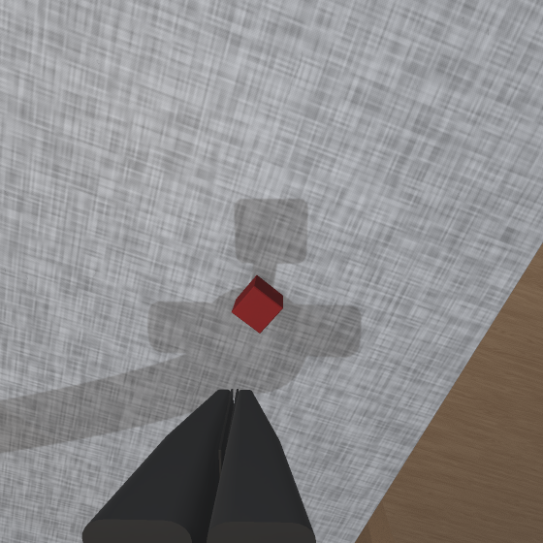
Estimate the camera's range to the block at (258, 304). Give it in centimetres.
19 centimetres
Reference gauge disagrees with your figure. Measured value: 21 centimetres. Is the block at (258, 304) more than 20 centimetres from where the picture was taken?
yes
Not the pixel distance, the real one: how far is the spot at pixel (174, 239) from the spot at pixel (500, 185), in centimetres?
23 centimetres
